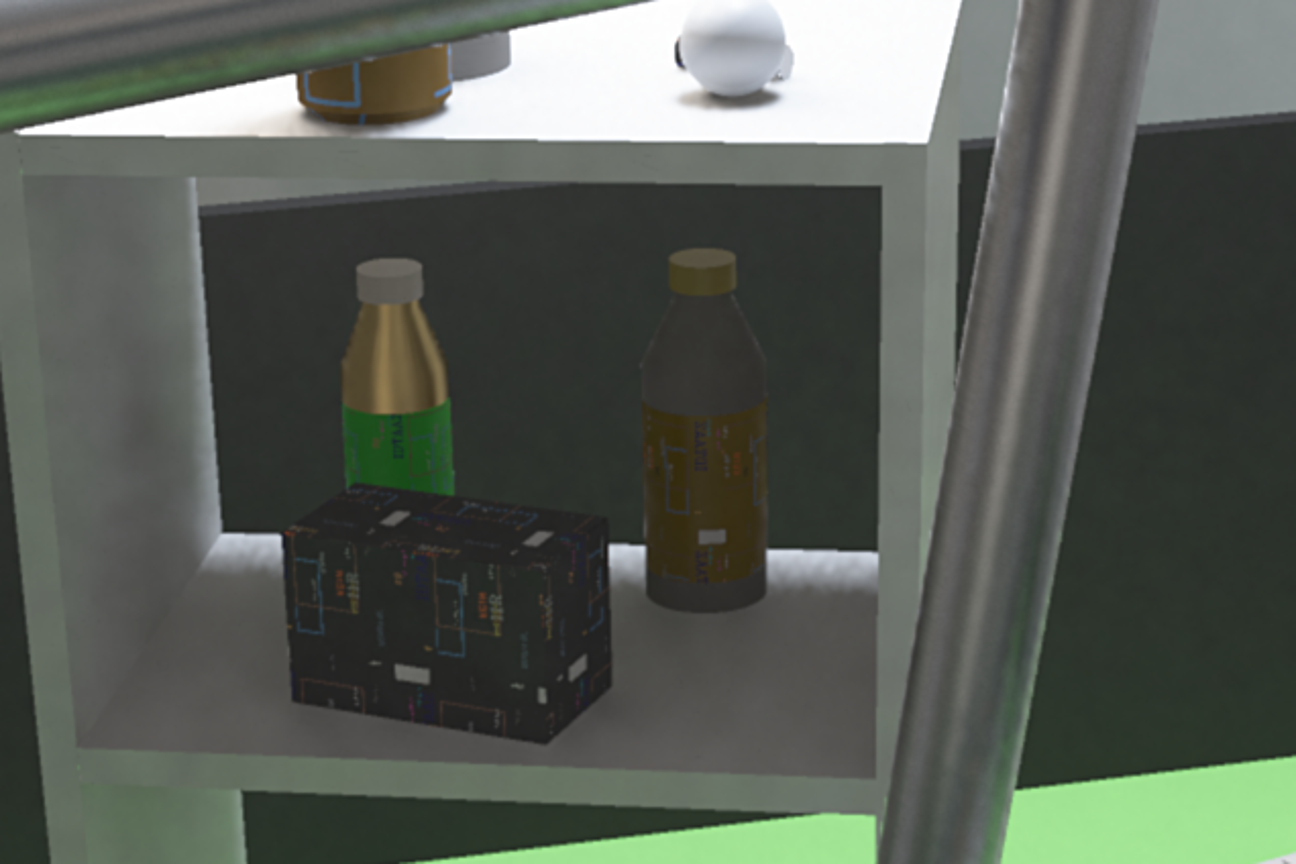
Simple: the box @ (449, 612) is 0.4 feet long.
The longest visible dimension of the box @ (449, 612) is 0.4 feet.
